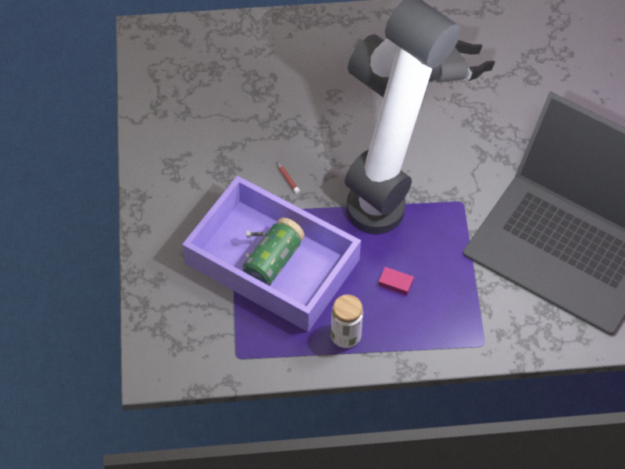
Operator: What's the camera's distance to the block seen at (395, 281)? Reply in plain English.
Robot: Roughly 2.63 m.
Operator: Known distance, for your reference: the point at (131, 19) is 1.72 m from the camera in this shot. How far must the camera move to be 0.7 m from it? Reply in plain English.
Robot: Going by the figure you gave, it's 1.02 m.
